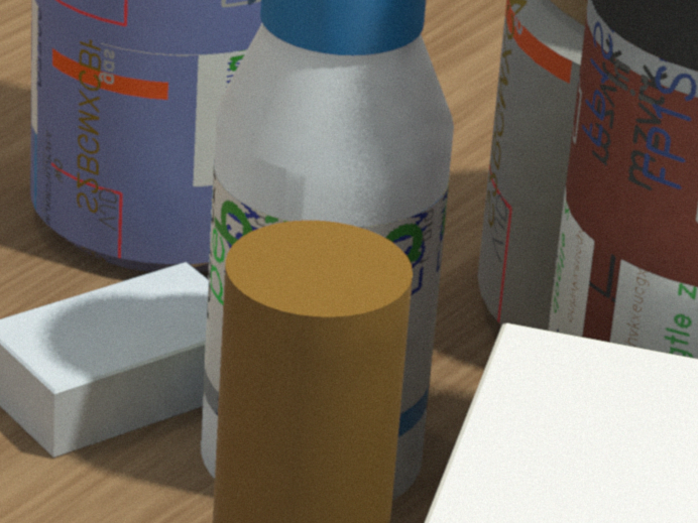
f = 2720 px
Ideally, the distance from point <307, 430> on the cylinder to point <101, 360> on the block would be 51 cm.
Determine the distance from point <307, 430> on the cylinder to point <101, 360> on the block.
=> 9.9 cm
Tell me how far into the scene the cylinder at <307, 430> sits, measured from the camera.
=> 45 cm
